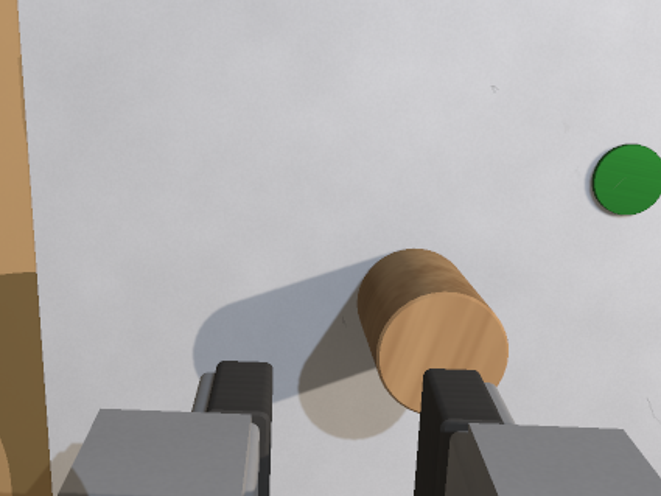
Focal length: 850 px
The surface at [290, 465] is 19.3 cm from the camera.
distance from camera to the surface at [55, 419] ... 18.6 cm
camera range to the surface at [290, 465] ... 19.3 cm
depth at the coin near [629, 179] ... 18.1 cm
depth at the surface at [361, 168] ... 17.8 cm
